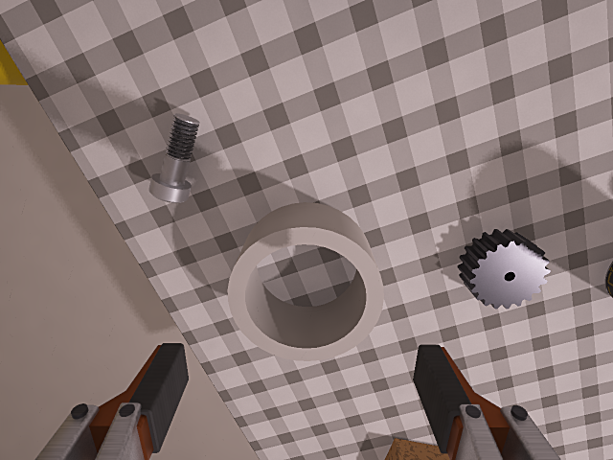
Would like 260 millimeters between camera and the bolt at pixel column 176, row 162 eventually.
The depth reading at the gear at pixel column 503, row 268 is 233 millimeters.
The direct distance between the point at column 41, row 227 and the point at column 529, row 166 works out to 1348 millimeters.
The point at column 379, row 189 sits 237 millimeters from the camera.
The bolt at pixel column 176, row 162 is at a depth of 212 millimeters.
